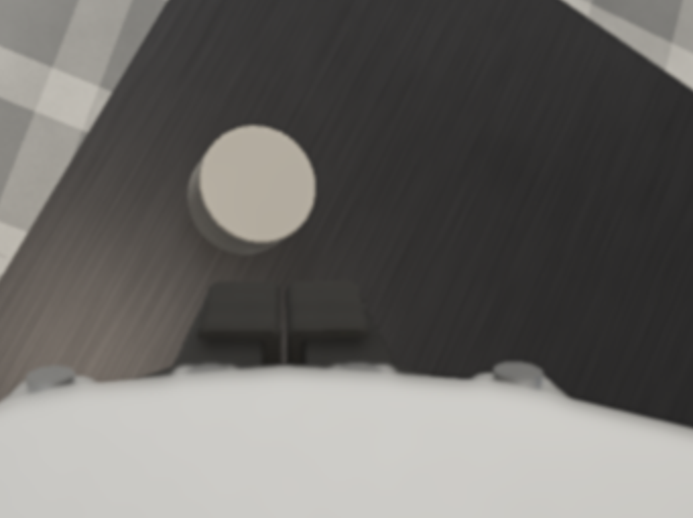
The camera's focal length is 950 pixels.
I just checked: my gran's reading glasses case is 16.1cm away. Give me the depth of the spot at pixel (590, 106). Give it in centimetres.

Around 34.5cm

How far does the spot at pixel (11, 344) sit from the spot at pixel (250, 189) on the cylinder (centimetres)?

Around 8.2cm

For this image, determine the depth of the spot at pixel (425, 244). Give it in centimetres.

Around 31.4cm

